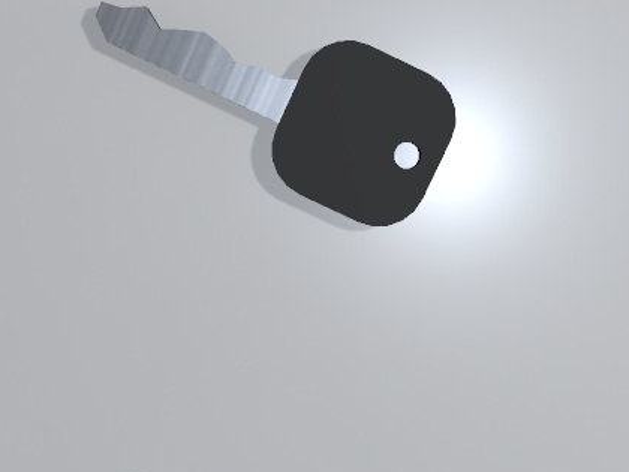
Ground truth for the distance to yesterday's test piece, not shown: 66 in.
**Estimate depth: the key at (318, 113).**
The distance from the camera to the key at (318, 113) is 5 in.

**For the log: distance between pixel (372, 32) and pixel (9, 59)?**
The Euclidean distance from pixel (372, 32) to pixel (9, 59) measures 2 in.

